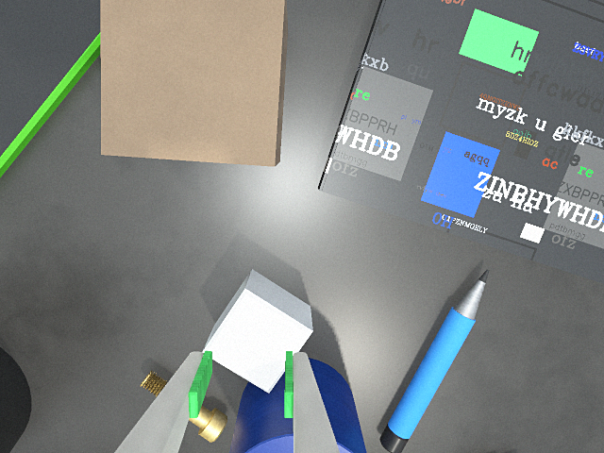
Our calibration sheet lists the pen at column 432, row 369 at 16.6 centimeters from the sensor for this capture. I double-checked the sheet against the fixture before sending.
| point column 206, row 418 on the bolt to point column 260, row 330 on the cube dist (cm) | 5 |
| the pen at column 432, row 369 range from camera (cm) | 16.6 |
